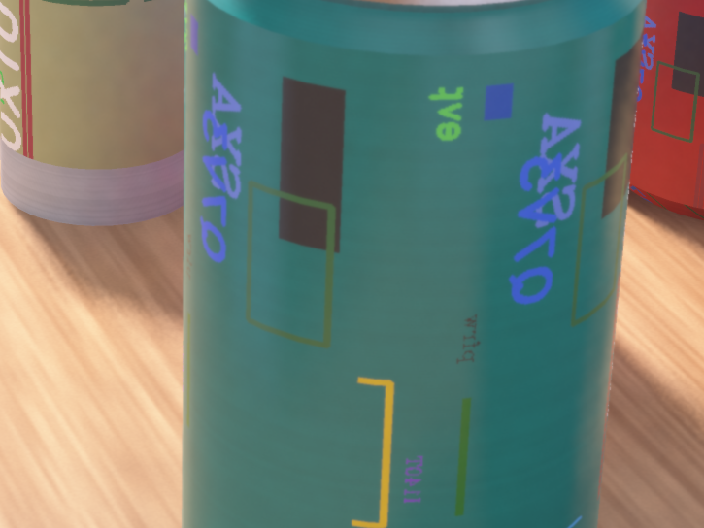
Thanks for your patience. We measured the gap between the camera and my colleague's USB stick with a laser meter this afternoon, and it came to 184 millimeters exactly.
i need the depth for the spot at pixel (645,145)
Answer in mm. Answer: 631 millimeters
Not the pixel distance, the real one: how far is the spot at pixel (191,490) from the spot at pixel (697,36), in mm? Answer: 206 millimeters
